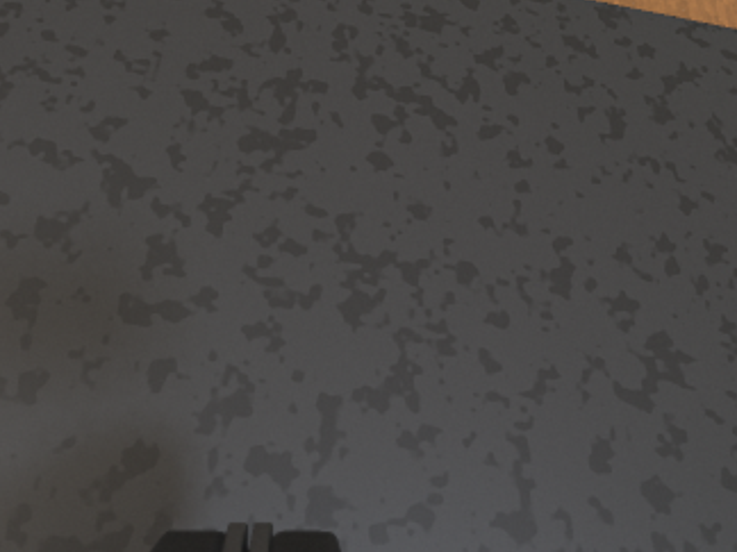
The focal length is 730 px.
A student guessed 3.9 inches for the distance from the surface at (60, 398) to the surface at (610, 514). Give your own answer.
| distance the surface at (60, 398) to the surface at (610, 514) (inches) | 4.7 |
